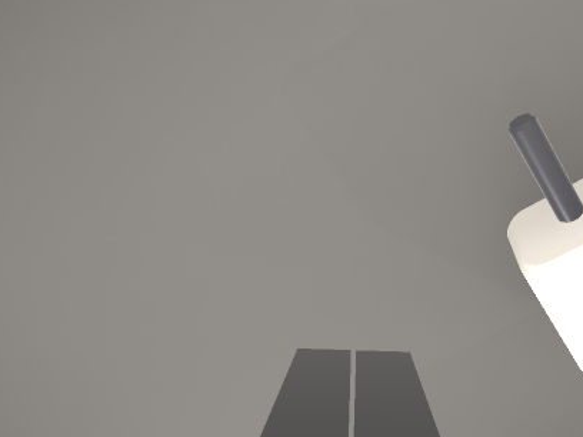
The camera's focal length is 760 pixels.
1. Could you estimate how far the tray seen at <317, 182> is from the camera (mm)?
125
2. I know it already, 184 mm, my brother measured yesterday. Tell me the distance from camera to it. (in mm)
184
